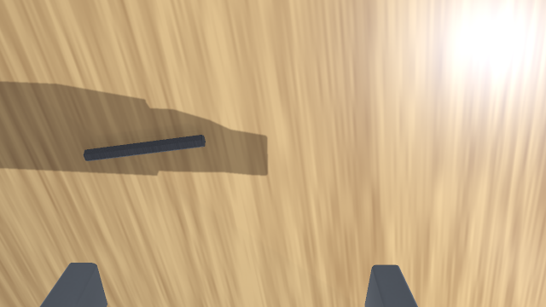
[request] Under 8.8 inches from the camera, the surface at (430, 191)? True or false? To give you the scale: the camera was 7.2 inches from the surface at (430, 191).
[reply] True
